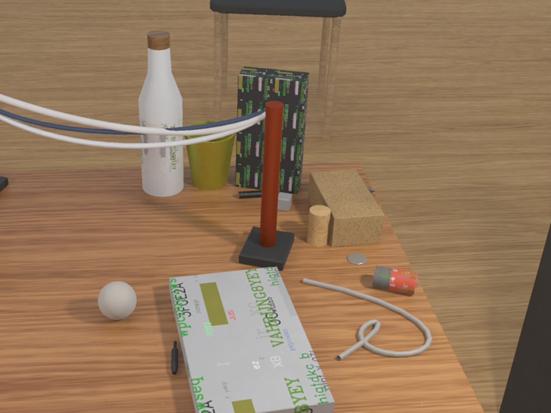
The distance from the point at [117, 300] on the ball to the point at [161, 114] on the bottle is 30cm.
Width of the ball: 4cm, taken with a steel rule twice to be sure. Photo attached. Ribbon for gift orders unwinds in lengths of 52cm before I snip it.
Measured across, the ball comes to 4cm.
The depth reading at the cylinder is 95cm.
